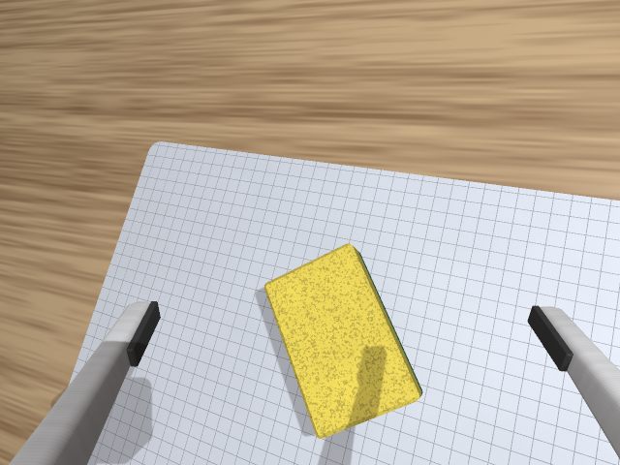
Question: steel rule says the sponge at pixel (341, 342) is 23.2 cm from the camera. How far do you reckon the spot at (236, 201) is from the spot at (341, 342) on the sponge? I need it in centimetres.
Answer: I get 12.9 cm.

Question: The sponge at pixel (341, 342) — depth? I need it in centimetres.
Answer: The depth is 23.2 cm.

